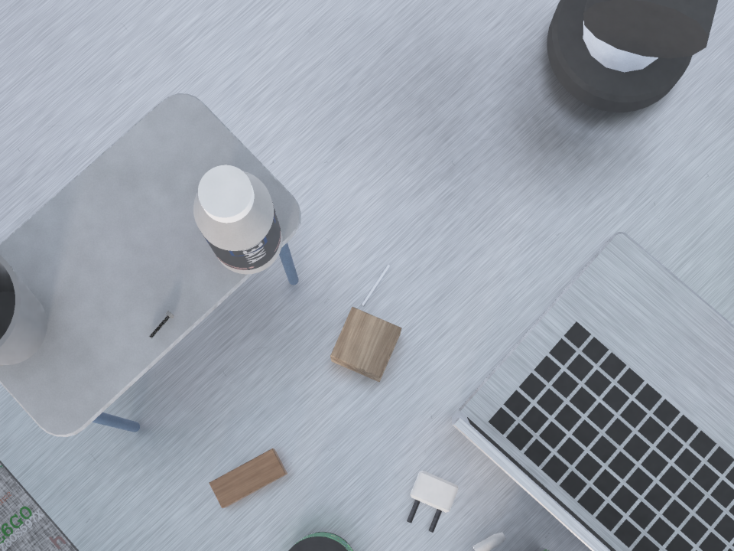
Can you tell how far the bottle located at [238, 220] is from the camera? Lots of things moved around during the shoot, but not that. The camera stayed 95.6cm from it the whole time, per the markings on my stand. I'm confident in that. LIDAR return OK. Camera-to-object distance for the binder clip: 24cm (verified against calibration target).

95.6cm

